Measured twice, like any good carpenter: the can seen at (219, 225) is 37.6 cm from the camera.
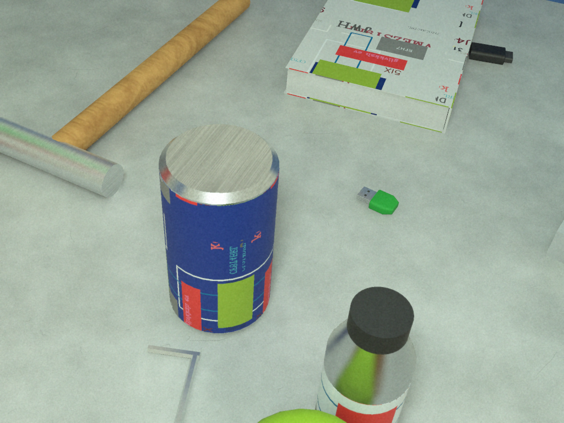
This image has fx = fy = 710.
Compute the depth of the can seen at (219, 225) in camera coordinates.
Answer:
37.6 cm
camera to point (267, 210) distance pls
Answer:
38.9 cm
